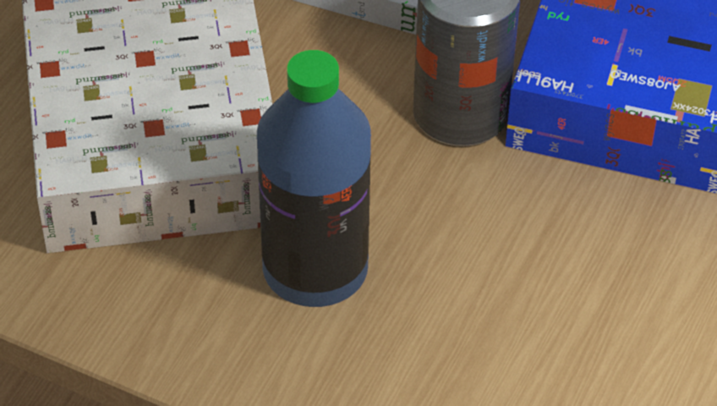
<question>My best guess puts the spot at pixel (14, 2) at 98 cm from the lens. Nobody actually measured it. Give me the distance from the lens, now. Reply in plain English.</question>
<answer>Roughly 143.6 cm from the viewpoint.</answer>
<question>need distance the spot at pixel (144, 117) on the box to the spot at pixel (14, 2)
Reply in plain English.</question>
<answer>They're about 20.6 cm apart.</answer>
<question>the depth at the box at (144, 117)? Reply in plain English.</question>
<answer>128.6 cm or so.</answer>
